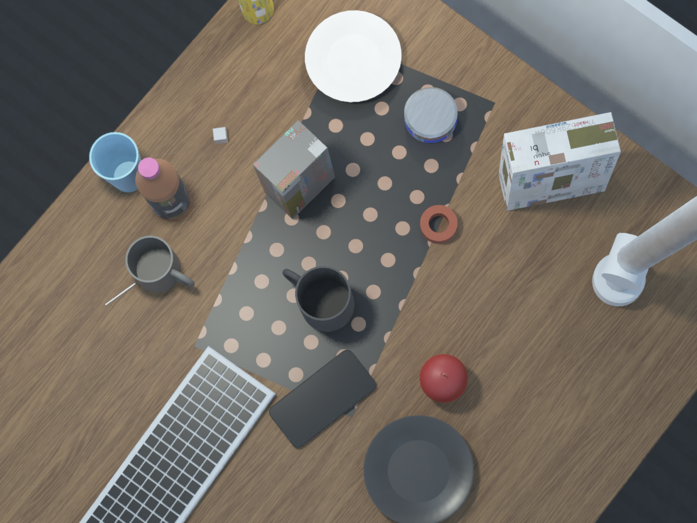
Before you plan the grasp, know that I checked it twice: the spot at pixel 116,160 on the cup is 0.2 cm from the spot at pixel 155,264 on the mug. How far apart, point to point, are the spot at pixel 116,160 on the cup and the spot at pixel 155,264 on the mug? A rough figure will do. I think there's been a mix-up: it looks like 0.2 meters, not 0.2 cm.
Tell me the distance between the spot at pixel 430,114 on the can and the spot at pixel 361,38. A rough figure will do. 0.2 meters
